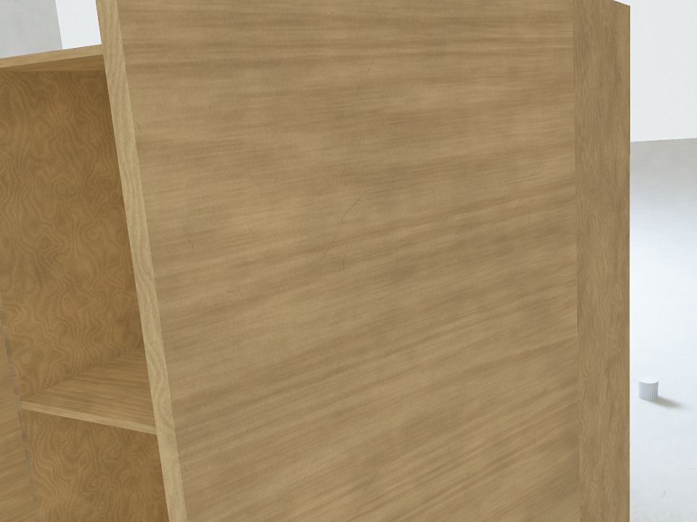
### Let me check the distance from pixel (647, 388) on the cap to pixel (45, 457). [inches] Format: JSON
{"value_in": 33.9}

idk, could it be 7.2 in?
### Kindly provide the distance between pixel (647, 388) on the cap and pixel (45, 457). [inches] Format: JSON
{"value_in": 33.9}

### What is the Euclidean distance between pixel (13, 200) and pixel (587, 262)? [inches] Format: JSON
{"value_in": 16.8}

